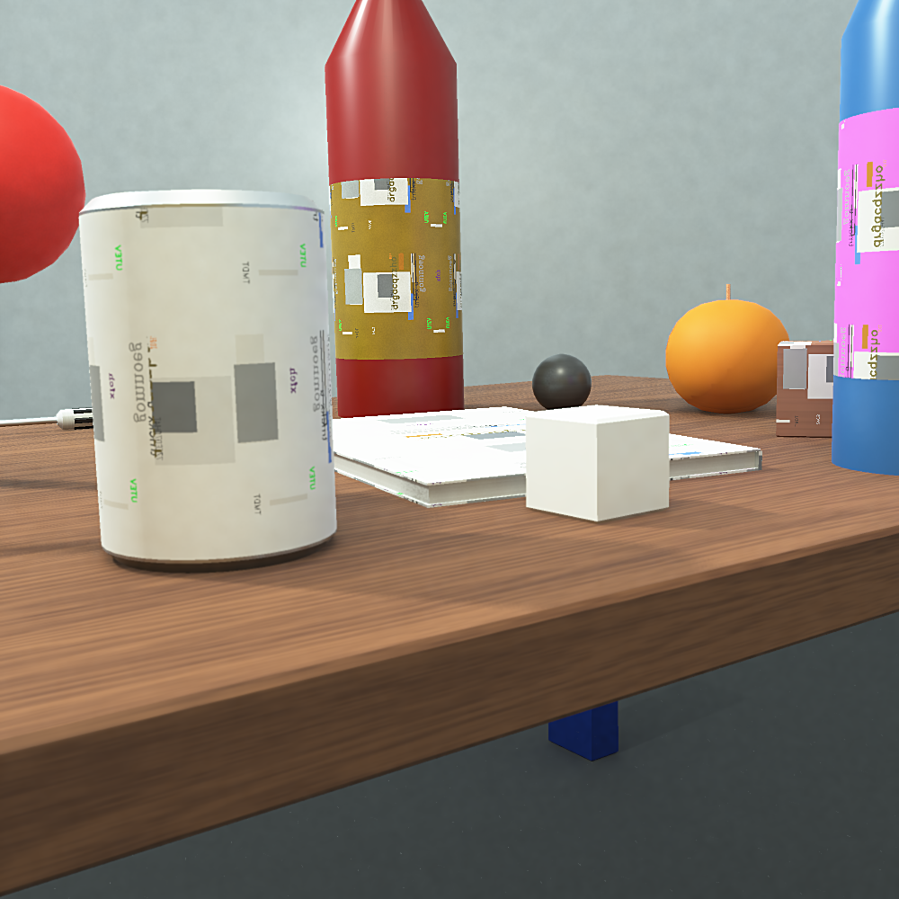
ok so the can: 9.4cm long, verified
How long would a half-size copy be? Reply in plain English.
Going by the figure you gave, it's 4.7cm.

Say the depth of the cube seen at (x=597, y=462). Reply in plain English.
Along the camera's viewing axis, the cube seen at (x=597, y=462) is 31.9cm out.

